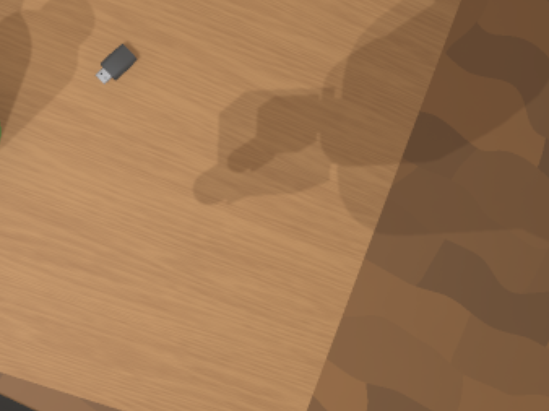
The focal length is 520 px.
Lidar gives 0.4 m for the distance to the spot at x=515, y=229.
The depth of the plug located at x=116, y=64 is 0.31 m.
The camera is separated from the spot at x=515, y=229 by 0.4 m.
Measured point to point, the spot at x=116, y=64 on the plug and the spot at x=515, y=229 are 0.3 m apart.
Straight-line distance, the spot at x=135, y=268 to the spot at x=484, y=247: 0.24 m.
